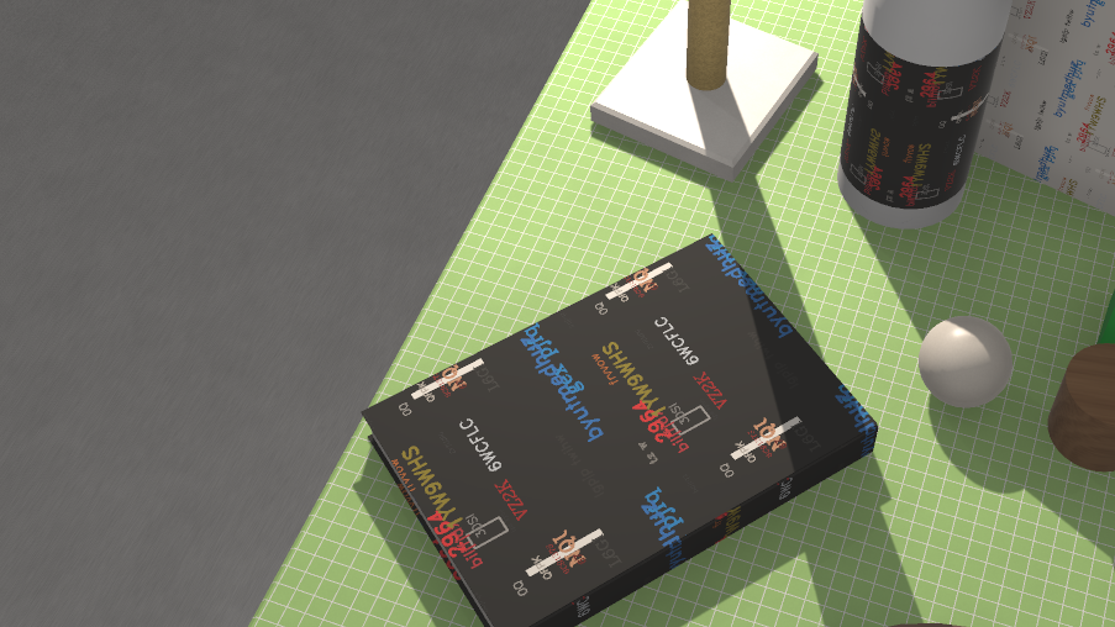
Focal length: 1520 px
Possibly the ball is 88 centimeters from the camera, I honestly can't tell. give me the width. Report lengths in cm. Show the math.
Distance from the camera: about 64.8 cm
Opposite edges: (919, 362), (1011, 362)
Size in the image = 1011 - 919 = 92 px
Physical size = distance from the camera * size in the image / focal length = 64.8 * 92 / 1520 = 3.9 cm
